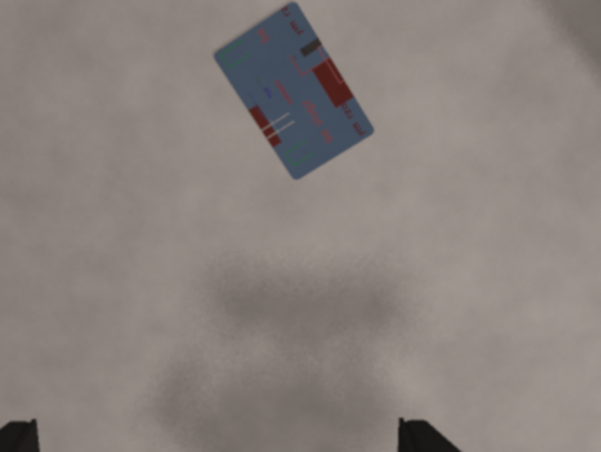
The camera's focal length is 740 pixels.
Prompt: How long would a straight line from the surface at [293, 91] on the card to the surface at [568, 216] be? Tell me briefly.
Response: About 17.5 centimetres.

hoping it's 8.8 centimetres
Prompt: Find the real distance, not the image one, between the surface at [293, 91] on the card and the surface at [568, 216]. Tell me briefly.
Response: It's about 17.5 centimetres.

